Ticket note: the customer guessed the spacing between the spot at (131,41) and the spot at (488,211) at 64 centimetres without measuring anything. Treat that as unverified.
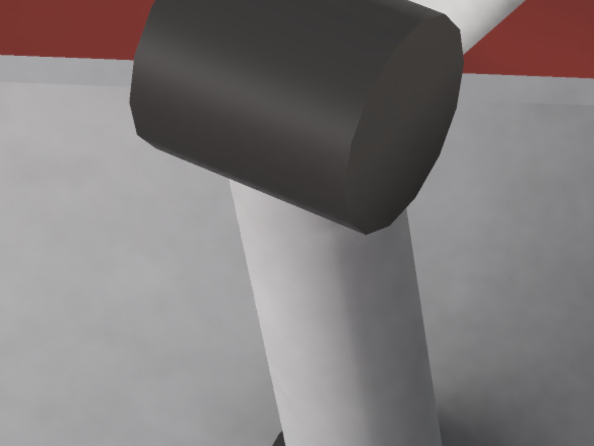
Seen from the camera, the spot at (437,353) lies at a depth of 172 centimetres.
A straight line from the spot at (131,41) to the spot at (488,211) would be 186 centimetres long.
